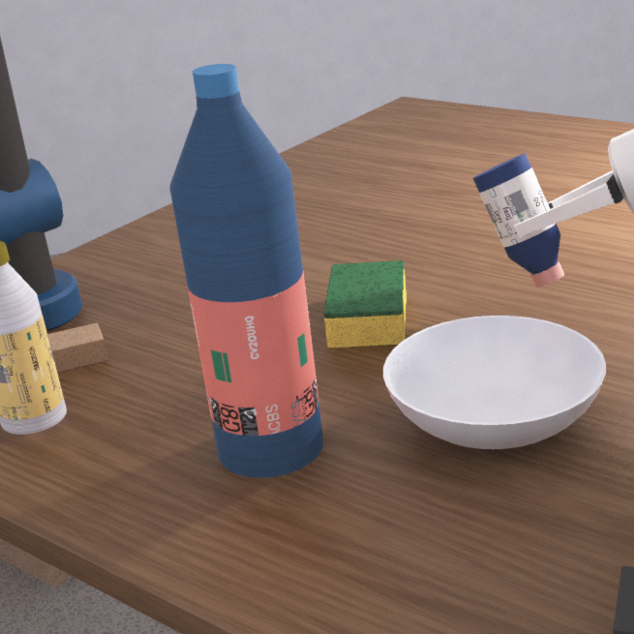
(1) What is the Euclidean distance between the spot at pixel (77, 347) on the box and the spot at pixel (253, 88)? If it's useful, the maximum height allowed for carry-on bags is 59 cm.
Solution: 288 cm
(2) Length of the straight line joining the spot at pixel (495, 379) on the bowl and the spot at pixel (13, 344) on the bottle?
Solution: 41 cm
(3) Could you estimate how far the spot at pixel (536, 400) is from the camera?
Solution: 90 cm
